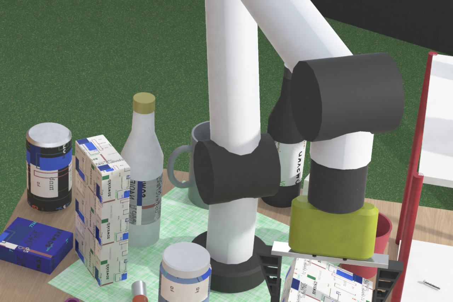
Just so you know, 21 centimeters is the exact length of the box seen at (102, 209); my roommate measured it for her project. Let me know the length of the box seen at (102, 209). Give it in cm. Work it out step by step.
True size = 21.0 cm, as given
Answer: 21.0 cm
